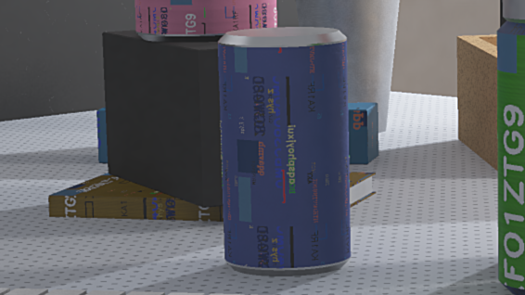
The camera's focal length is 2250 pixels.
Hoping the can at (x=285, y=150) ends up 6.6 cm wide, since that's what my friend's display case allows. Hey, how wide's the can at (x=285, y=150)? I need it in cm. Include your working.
Depth ≈ 115.1 cm
Edges: (221, 153), (347, 150)
Apparent size = √((347 - 221)² + (153 - 150)²) = 126 px
Real size = depth · apparent size / focal length = 115.1 · 126 / 2250 = 6.4 cm
